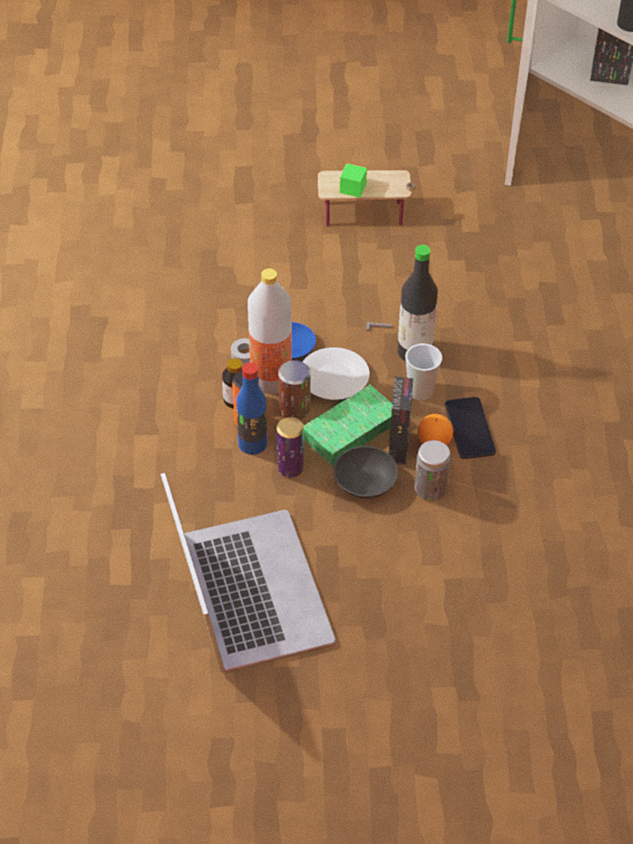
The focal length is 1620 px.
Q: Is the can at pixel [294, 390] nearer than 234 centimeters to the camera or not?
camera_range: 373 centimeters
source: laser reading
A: no
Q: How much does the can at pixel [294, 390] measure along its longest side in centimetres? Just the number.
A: 14
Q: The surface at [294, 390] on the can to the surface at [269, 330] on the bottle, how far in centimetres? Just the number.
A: 15
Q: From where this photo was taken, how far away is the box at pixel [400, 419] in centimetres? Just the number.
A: 362
